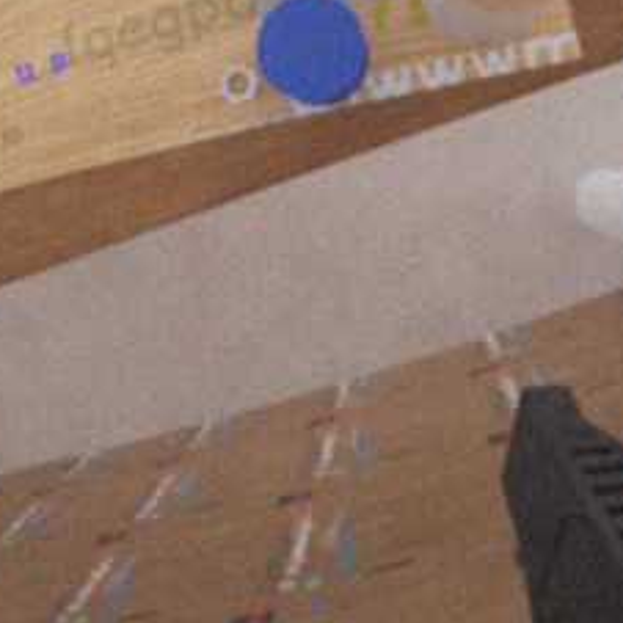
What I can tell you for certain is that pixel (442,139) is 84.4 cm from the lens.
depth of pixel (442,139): 84.4 cm.
